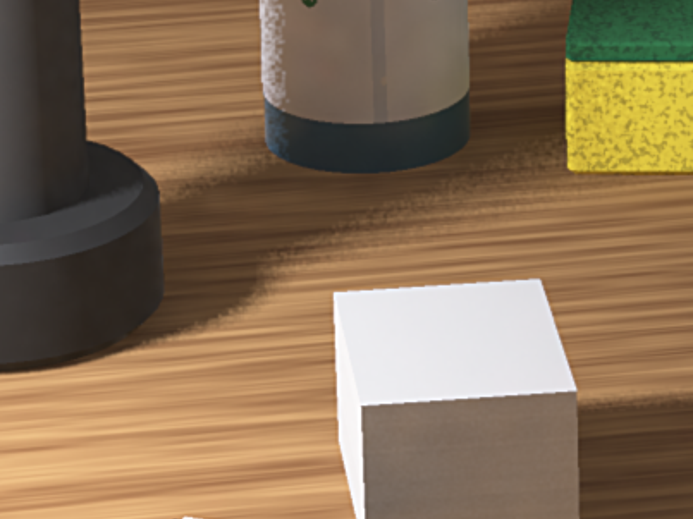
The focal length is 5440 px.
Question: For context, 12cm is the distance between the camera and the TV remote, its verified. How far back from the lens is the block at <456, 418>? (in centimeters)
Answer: 127

